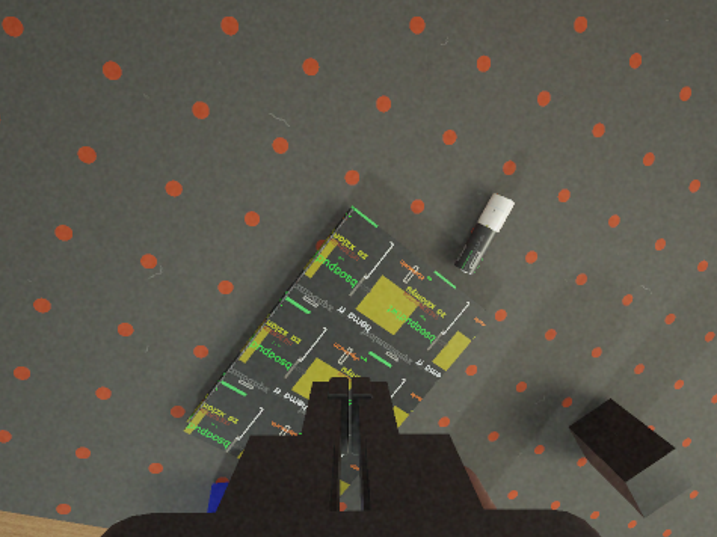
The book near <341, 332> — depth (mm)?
Maybe 346 millimetres.
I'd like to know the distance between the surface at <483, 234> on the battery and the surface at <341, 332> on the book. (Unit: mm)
Looks like 136 millimetres.
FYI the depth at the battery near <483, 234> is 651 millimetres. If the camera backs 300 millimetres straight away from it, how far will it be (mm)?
Going by the figure you gave, it's 951 millimetres.
